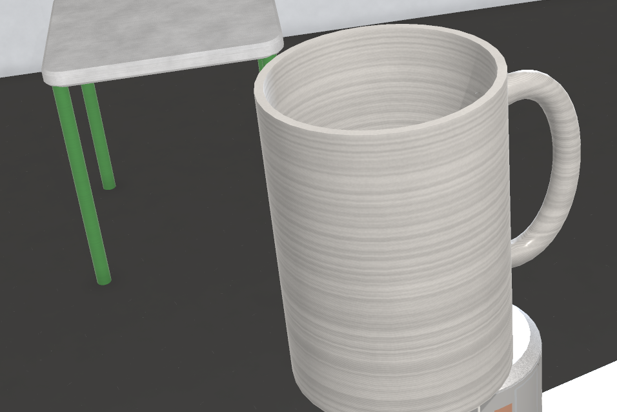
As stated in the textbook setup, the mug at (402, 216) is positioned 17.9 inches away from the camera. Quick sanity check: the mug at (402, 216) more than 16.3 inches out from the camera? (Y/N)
Y
